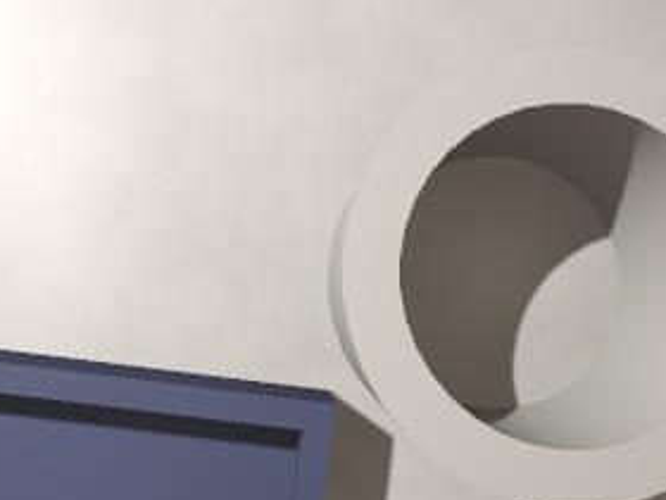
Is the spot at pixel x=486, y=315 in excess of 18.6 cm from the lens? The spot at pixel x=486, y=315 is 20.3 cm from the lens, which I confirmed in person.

yes

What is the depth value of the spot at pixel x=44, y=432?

approximately 18.5 cm

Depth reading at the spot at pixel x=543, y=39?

approximately 21.3 cm

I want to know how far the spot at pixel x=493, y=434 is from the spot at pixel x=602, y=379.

approximately 6.6 cm

